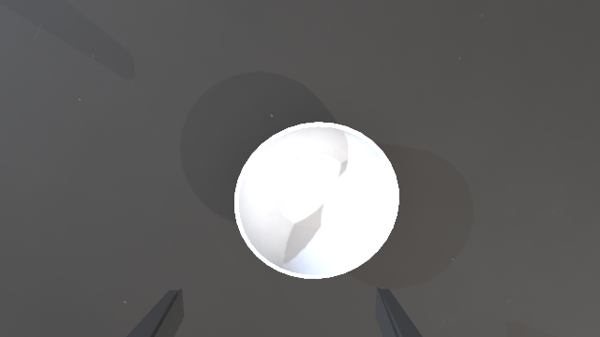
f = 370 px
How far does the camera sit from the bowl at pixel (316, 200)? about 29.4 cm
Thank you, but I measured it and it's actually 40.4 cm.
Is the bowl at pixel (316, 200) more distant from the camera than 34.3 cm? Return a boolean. true
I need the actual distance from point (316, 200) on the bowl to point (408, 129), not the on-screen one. about 12.7 cm
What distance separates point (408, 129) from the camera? about 39.7 cm
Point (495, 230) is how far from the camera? about 43.5 cm
